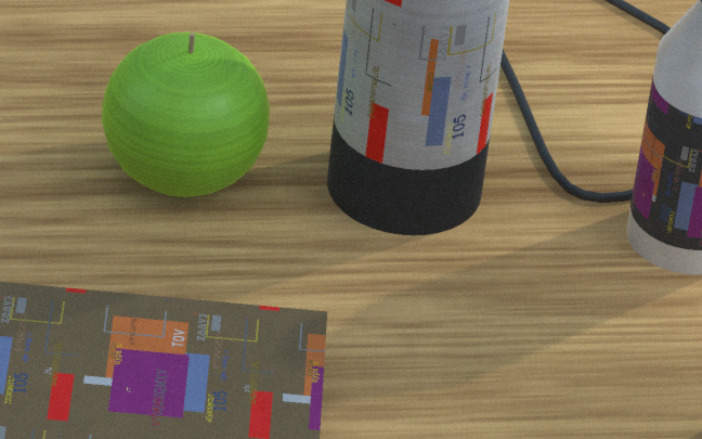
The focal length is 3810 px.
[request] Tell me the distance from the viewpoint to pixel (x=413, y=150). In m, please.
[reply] 1.8 metres
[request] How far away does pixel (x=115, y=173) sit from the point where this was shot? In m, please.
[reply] 1.85 metres
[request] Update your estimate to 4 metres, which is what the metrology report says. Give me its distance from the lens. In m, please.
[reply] 4 metres
